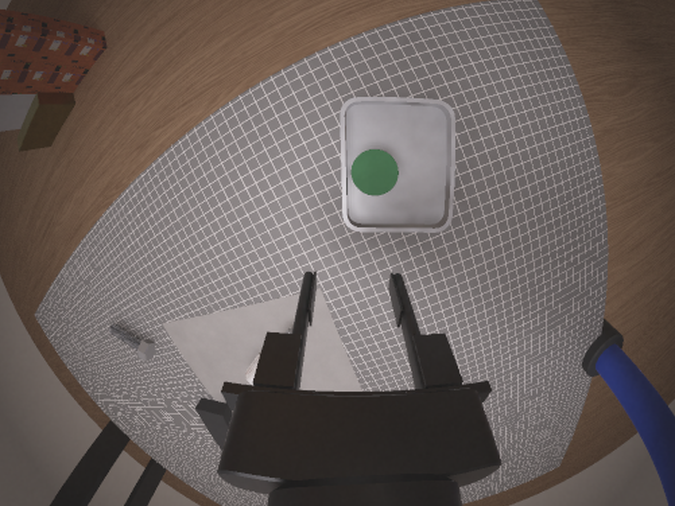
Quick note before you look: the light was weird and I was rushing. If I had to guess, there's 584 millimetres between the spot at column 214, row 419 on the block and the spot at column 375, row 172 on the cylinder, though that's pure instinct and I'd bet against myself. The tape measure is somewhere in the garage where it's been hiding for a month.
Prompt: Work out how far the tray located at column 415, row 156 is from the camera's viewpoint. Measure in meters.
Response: 0.226

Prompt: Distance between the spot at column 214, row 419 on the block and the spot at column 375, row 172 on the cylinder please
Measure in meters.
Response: 0.44

